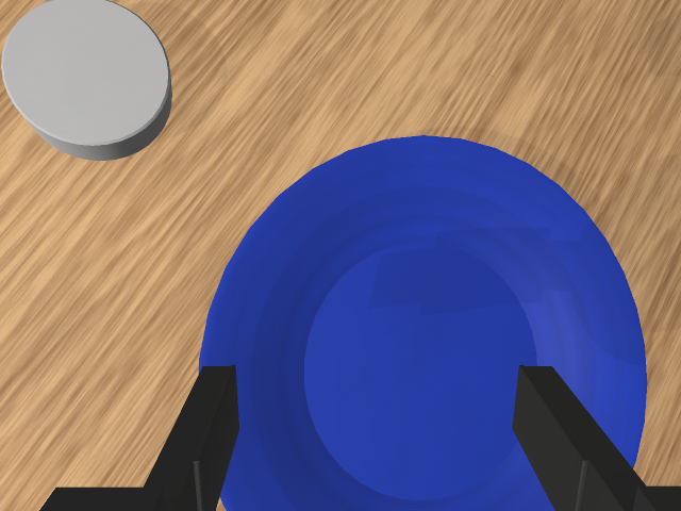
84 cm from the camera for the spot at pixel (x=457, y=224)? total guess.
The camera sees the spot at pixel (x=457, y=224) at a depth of 22 cm.
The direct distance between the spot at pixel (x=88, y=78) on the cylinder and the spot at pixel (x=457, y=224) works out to 15 cm.
